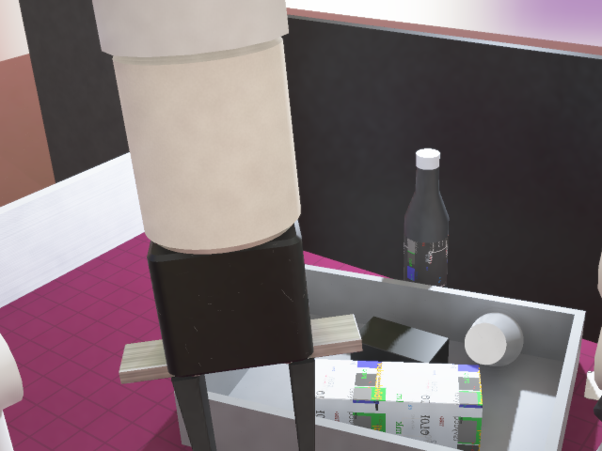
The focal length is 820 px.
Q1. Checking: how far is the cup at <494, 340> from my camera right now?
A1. Maybe 92.2 centimetres.

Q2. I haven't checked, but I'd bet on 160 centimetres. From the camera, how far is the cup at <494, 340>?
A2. It's 92.2 centimetres away.

